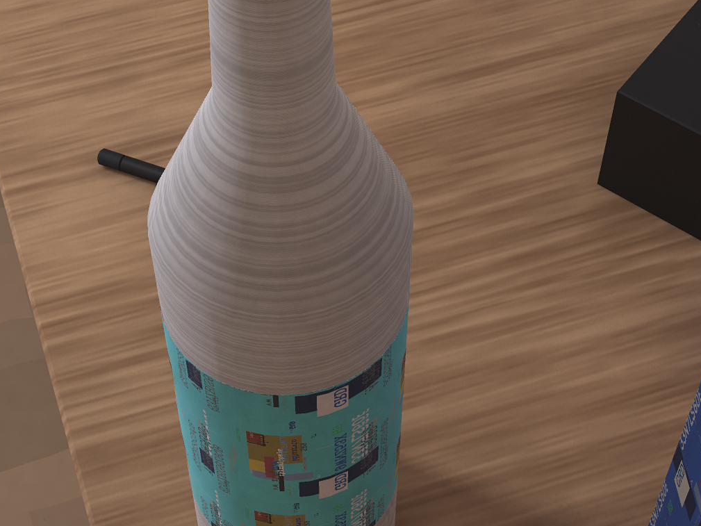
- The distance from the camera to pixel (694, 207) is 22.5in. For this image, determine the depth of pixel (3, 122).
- ~24.3in
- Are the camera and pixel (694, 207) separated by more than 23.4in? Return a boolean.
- false
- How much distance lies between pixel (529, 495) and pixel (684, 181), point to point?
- ~5.4in
